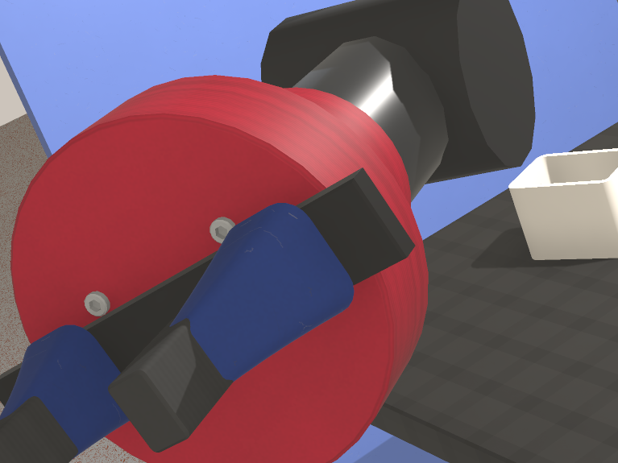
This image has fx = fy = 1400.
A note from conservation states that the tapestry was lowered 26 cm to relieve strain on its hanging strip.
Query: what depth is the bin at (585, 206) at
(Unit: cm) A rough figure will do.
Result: The range from the camera to the bin at (585, 206) is 105 cm.
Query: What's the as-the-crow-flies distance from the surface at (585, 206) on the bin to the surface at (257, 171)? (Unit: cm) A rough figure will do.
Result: The 3D distance between the surface at (585, 206) on the bin and the surface at (257, 171) comes to 83 cm.
